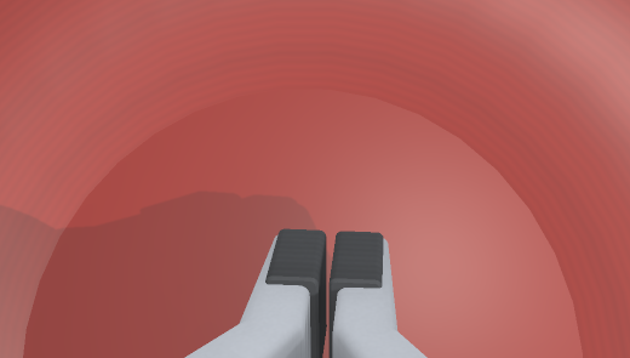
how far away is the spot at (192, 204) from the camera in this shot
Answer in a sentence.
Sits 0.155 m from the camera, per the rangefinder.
Measured from the camera, the spot at (192, 204) is 0.155 m away.
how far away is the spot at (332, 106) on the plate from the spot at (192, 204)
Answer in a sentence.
The direct distance between the spot at (332, 106) on the plate and the spot at (192, 204) works out to 0.038 m.
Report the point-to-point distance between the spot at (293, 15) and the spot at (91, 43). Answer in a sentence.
As the crow flies, the spot at (293, 15) to the spot at (91, 43) is 0.046 m.
